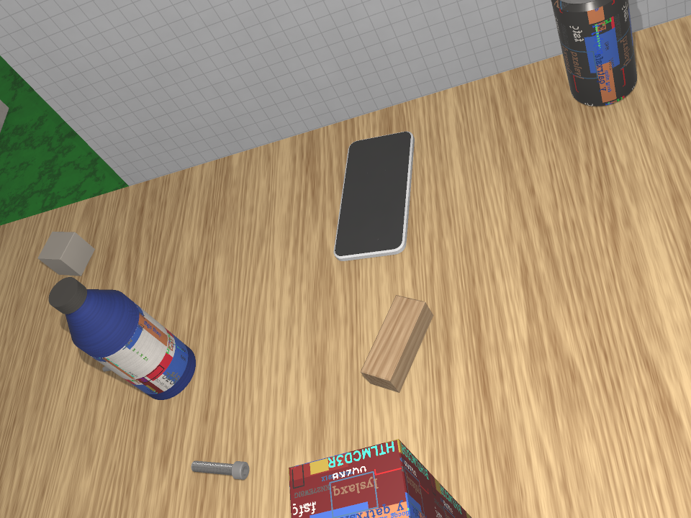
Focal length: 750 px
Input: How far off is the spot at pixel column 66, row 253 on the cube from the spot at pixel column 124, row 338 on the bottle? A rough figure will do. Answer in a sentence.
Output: That's roughly 26 centimetres.
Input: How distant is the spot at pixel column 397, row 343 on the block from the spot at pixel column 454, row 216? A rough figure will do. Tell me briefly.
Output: About 16 centimetres, straight-line.
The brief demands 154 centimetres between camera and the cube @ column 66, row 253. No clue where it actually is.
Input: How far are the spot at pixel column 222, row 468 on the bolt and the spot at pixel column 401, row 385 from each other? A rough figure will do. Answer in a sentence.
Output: I get 18 centimetres.
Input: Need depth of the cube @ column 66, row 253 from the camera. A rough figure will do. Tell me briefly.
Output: Depth: 89 centimetres.
